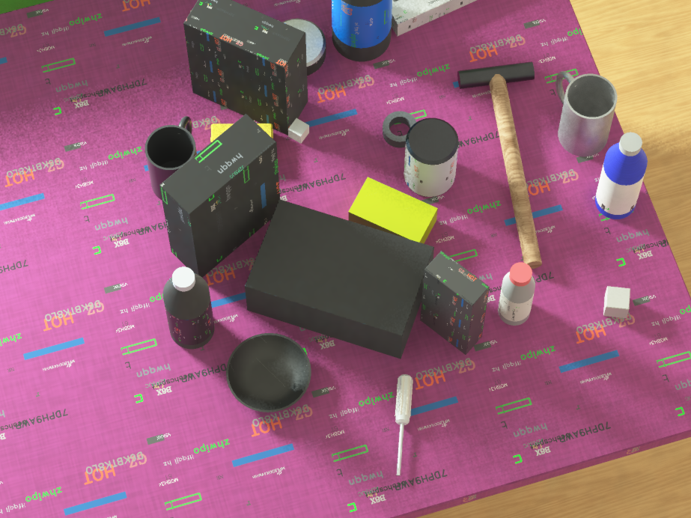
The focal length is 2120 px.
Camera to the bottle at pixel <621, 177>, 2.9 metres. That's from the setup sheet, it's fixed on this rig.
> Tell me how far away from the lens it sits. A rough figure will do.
2.9 metres
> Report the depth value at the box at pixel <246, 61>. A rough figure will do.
2.9 metres
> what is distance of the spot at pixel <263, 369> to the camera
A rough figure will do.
2.9 metres
